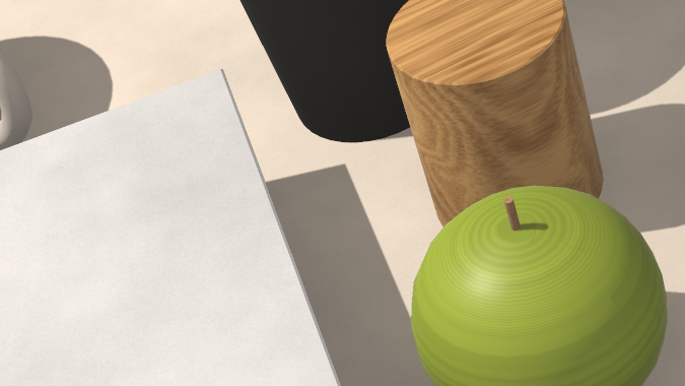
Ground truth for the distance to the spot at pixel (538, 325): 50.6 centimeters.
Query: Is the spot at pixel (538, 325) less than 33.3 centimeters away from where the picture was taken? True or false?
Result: False
